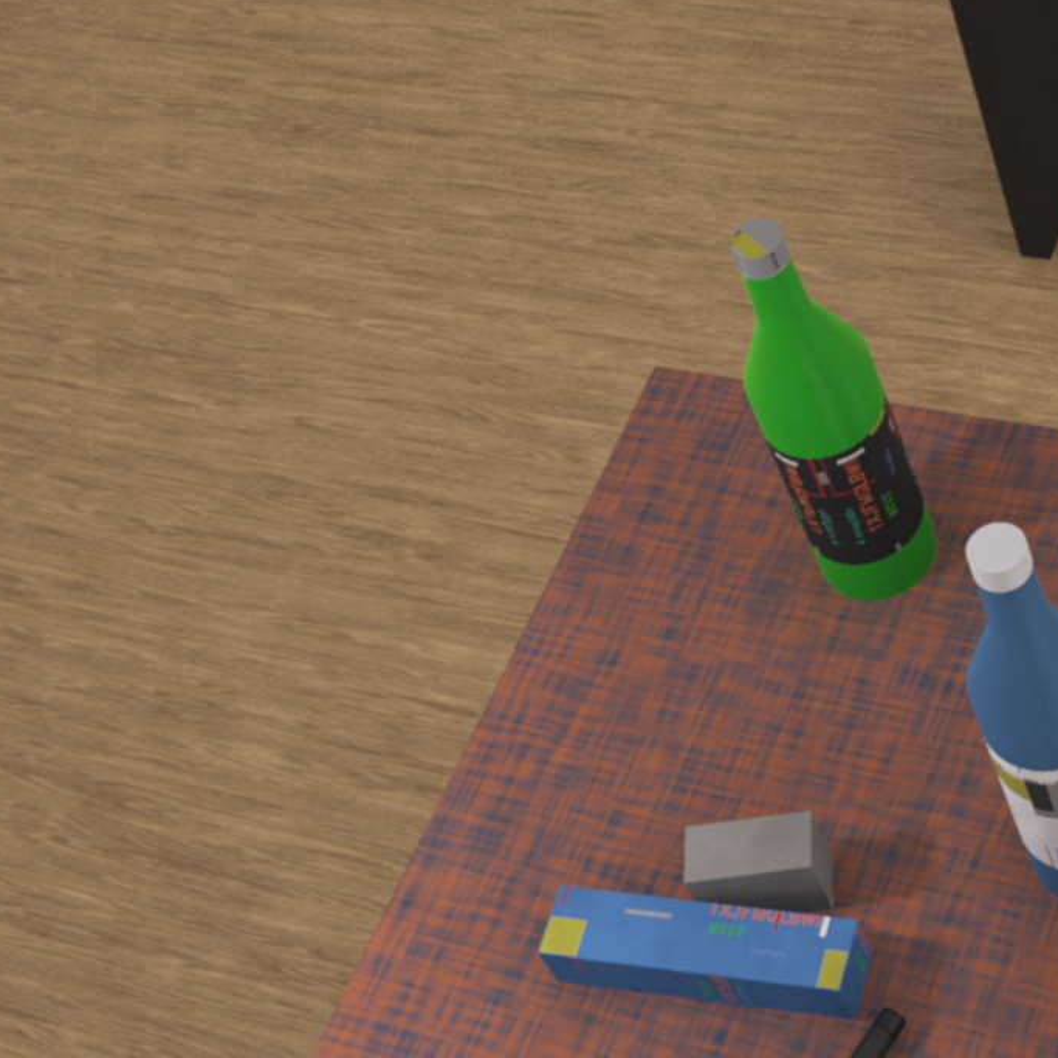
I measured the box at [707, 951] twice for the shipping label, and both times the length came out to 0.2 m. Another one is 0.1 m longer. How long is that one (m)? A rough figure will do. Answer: 0.3 m.
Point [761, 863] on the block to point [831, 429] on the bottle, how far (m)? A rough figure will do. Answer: About 0.3 m.
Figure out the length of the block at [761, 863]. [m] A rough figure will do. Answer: About 0.1 m.
